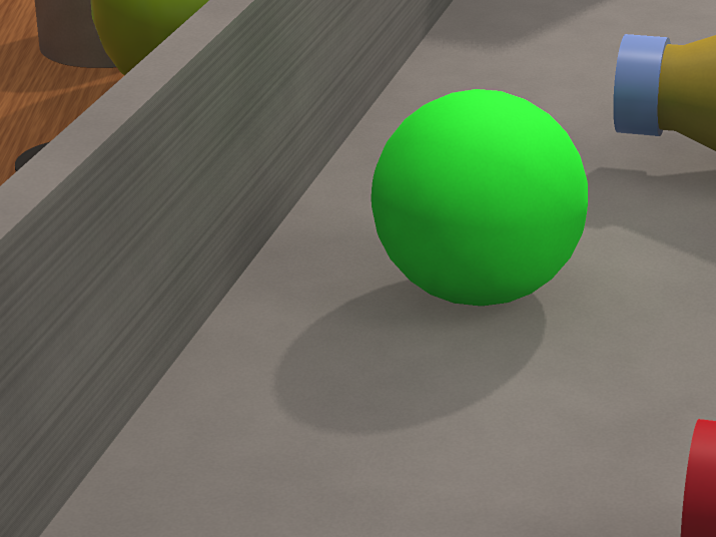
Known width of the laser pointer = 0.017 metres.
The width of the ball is 0.06 metres.
